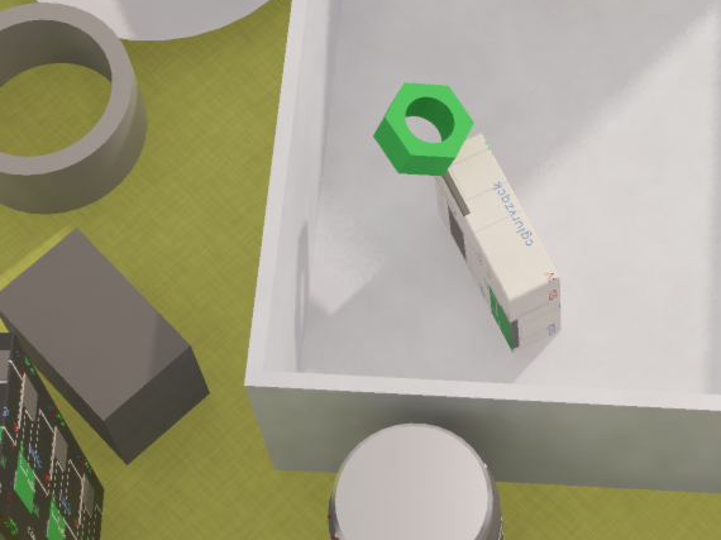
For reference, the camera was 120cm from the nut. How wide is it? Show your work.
Depth ≈ 120.0 cm (as stated)
Opposite edges: (388, 110), (459, 149)
Size in the image = √((459 − 388)² + (149 − 110)²) = 81 px
Focal length ≈ 2500 px
True size = depth × size in the image / focal length = 120.0 × 81 / 2500 = 3.9 cm
